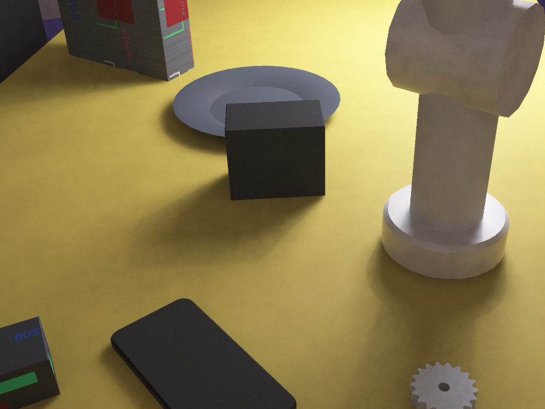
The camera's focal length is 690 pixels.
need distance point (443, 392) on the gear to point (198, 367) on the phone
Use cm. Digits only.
16.9
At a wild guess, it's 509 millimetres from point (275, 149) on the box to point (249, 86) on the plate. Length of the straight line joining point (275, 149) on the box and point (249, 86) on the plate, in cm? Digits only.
26.3
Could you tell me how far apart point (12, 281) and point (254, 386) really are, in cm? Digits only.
24.5
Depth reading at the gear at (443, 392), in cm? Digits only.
45.3
